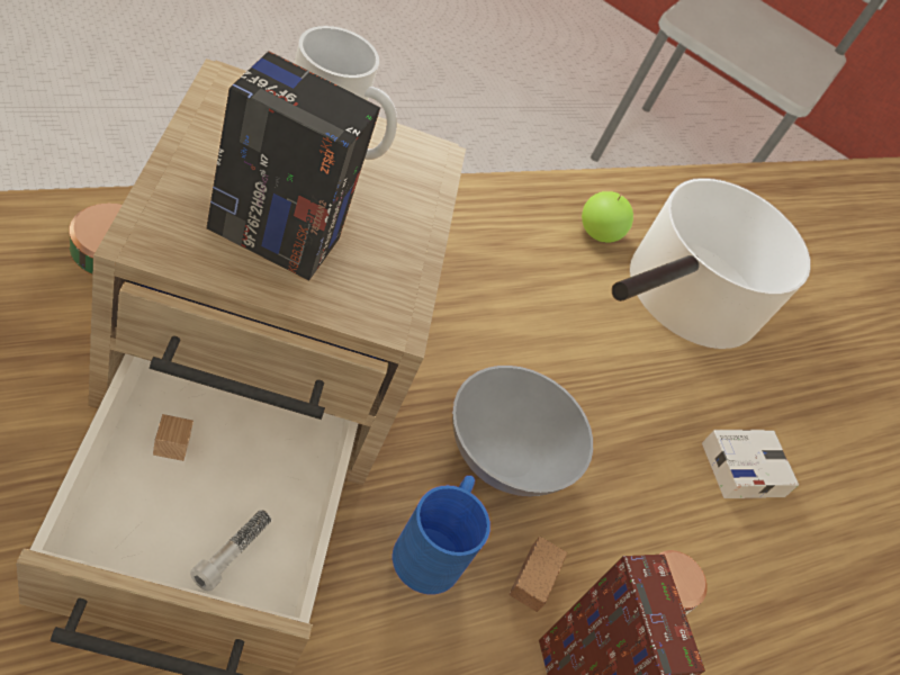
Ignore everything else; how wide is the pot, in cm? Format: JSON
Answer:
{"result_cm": 18.6}
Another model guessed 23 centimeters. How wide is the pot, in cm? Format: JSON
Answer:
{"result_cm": 18.6}
